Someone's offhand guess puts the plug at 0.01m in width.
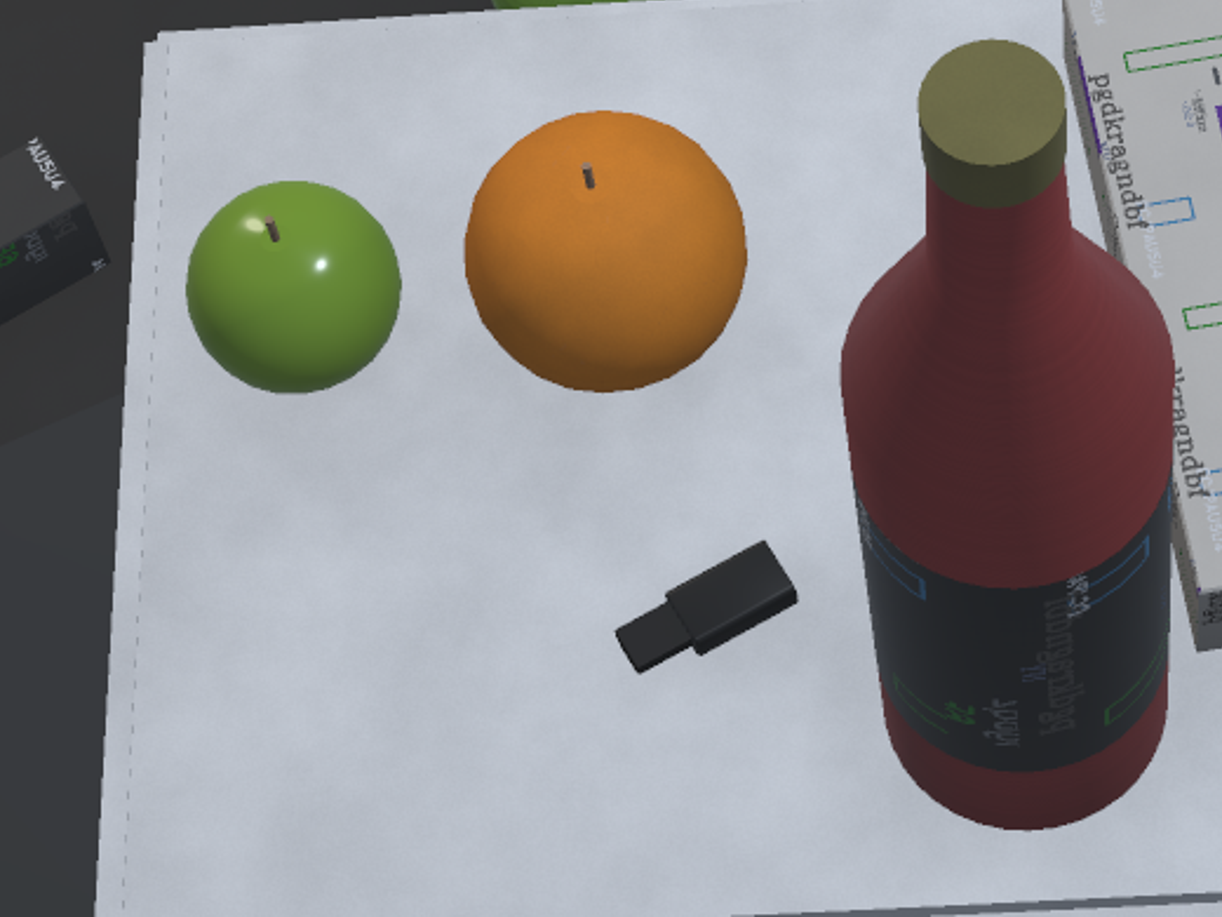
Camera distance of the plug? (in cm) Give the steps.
Physical size ≈ 1.9 cm
Endpoints: (689, 582), (721, 642)
Size in the image = √((721 − 689)² + (642 − 582)²) = 68 px
Focal length ≈ 4080 px
Depth = focal length × physical size / size in the image = 4080 × 1.9 / 68 = 114.0 cm
